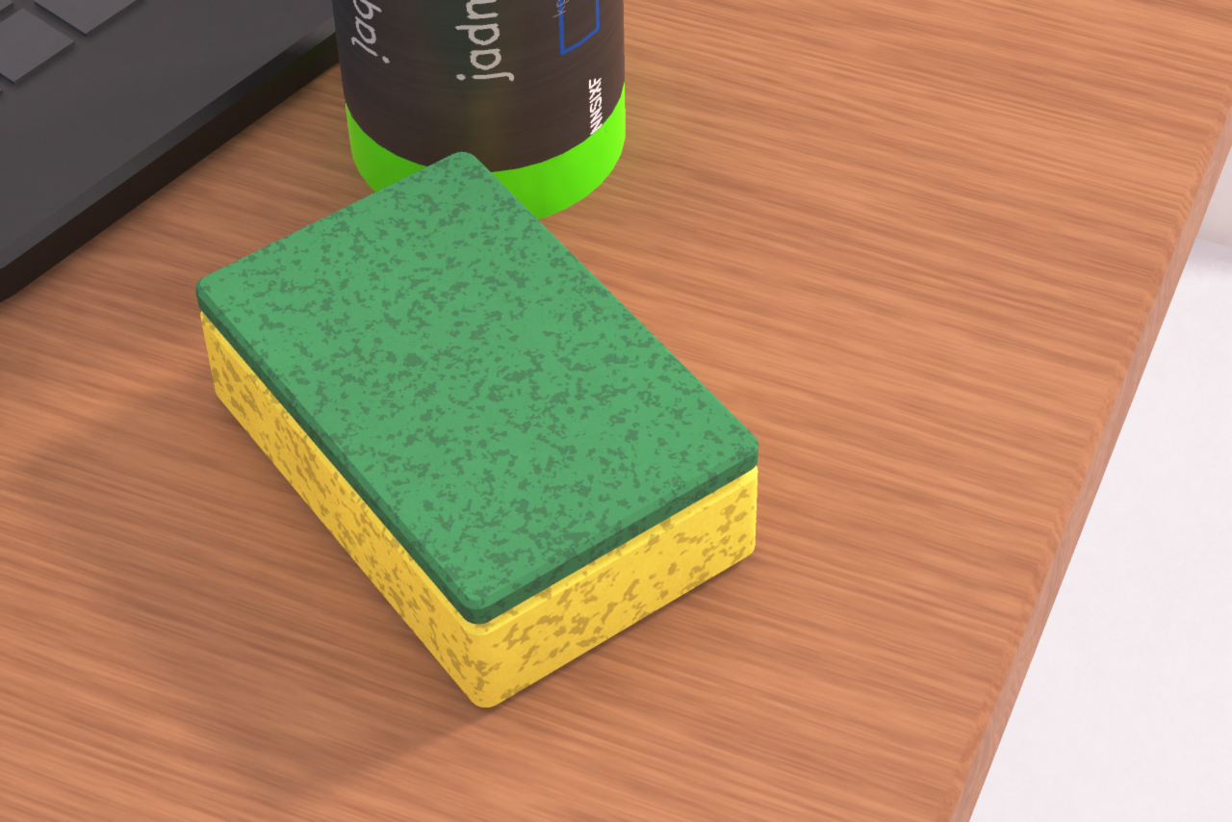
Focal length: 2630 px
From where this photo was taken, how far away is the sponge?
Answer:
Roughly 442 mm
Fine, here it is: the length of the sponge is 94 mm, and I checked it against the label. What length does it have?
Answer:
94 mm
